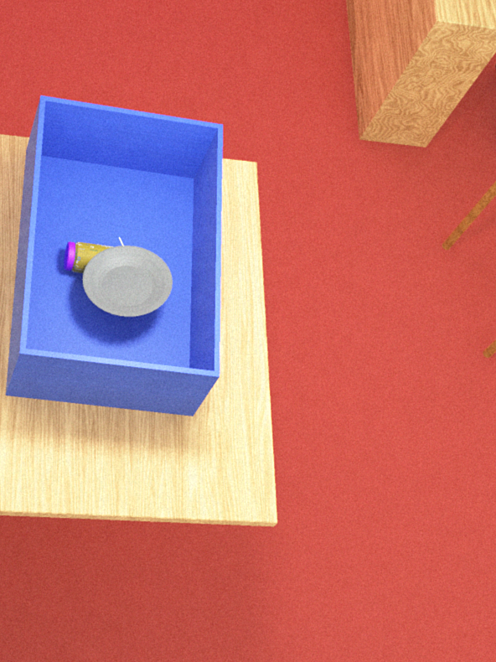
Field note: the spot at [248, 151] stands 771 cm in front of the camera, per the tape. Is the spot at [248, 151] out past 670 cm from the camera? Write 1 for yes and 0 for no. 1
